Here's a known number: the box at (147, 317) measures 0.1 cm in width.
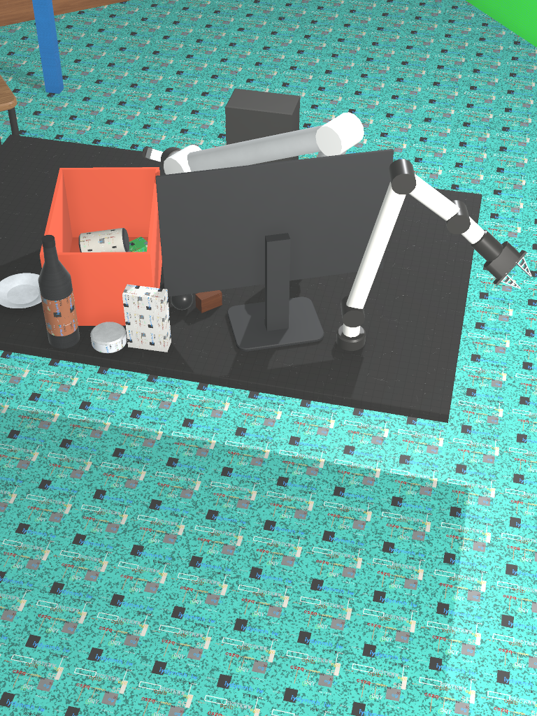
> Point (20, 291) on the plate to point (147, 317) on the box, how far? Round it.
0.4 metres
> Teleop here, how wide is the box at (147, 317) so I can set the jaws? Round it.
I think there's been a mix-up: it looks like 0.1 metres, not 0.1 cm.
